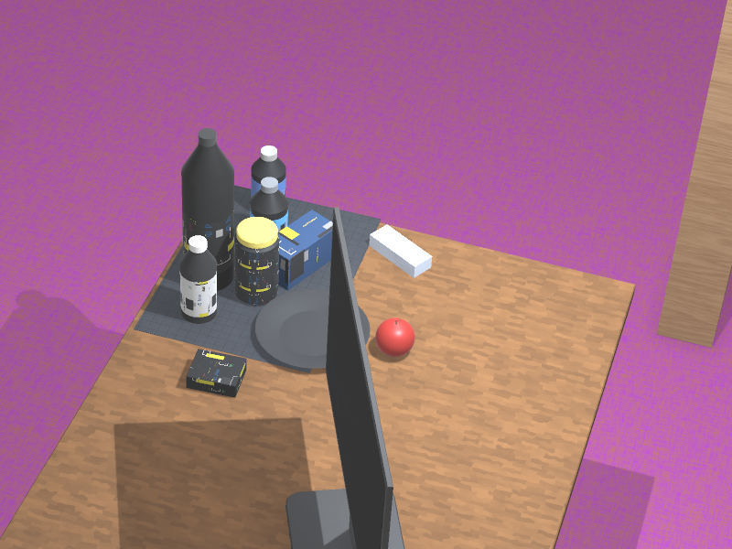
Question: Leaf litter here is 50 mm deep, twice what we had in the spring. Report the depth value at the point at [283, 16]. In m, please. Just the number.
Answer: 5.33

